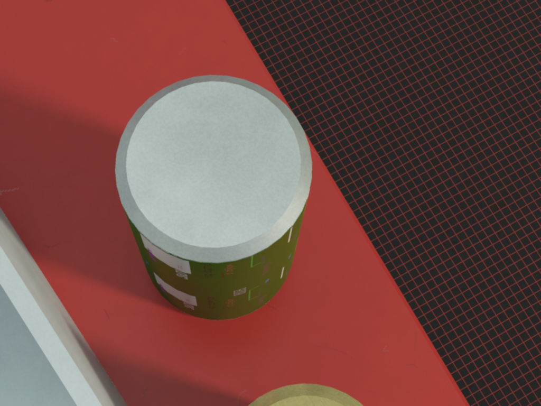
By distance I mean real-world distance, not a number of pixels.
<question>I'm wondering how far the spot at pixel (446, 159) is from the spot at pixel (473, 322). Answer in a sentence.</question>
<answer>Measured in 3D, the distance from the spot at pixel (473, 322) to the spot at pixel (446, 159) is 22.3 cm.</answer>
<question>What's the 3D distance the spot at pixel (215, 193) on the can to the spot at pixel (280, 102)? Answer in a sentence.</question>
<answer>Measured point to point, the spot at pixel (215, 193) on the can and the spot at pixel (280, 102) are 4 cm apart.</answer>
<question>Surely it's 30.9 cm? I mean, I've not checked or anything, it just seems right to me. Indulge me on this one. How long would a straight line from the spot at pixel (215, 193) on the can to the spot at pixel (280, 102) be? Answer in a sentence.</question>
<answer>The direct distance between the spot at pixel (215, 193) on the can and the spot at pixel (280, 102) works out to 4 cm.</answer>
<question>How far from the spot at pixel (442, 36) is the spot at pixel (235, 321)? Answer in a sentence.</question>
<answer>From the spot at pixel (235, 321) to the spot at pixel (442, 36) it is 108.9 cm.</answer>
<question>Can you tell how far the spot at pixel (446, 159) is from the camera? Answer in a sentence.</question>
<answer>The spot at pixel (446, 159) sits 143.3 cm from the camera.</answer>
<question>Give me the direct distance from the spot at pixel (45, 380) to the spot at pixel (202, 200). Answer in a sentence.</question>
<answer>The 3D distance between the spot at pixel (45, 380) and the spot at pixel (202, 200) comes to 14.5 cm.</answer>
